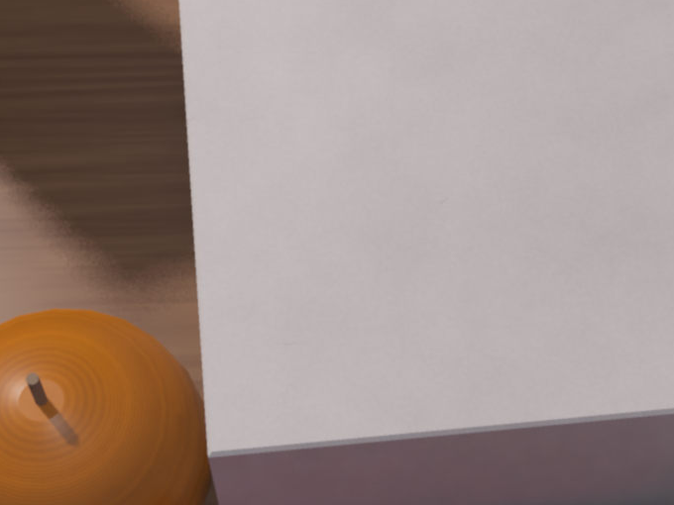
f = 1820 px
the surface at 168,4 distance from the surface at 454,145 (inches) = 5.2
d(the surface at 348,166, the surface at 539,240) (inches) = 1.6
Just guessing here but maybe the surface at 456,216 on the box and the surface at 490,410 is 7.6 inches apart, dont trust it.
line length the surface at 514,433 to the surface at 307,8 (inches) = 4.1
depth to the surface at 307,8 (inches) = 15.3
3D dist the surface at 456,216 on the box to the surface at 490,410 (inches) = 1.7
